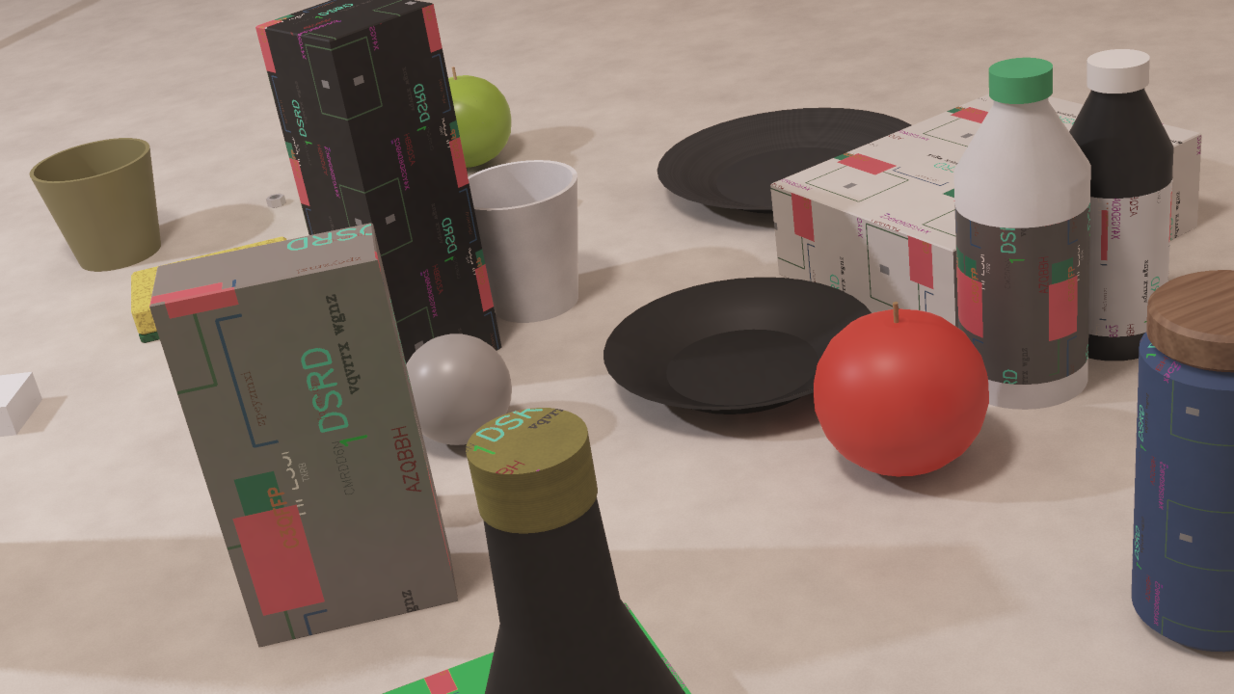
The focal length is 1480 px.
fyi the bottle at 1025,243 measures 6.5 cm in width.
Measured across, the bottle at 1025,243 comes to 6.5 cm.
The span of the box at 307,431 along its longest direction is 18.3 cm.
